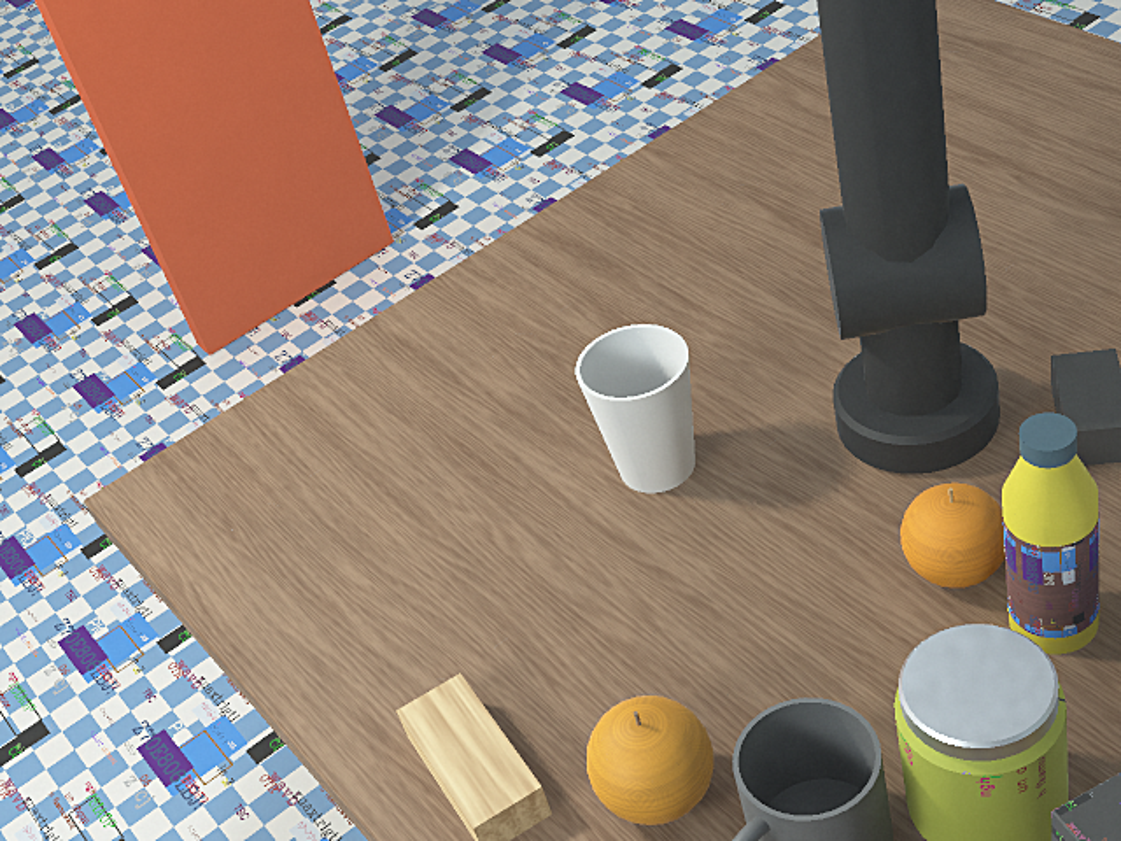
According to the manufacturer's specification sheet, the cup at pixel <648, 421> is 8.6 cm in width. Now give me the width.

8.6 cm

